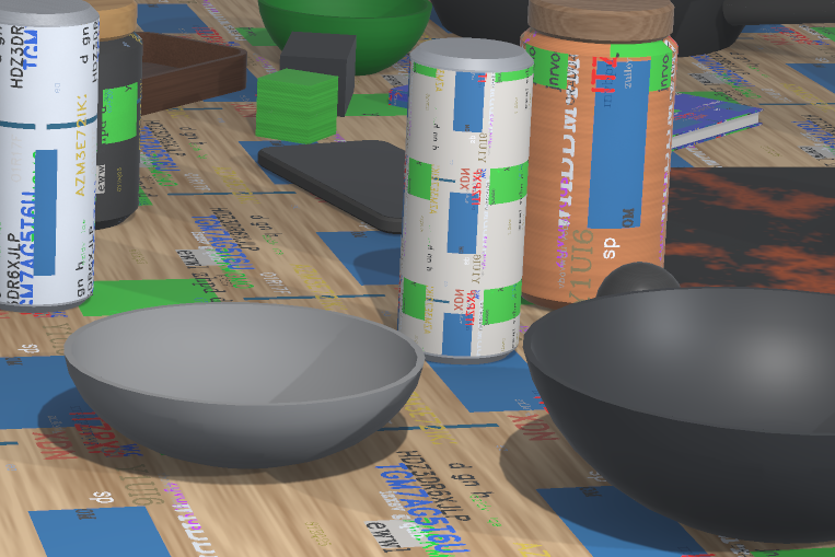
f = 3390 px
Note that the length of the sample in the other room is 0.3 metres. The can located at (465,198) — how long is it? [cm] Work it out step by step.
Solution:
Distance ≈ 144.9 cm
Edge pixels: (455, 364), (472, 38)
Apparent size = √((472 - 455)² + (364 - 38)²) = 326 px
Physical size = distance × apparent size / focal length = 144.9 × 326 / 3390 = 13.9 cm
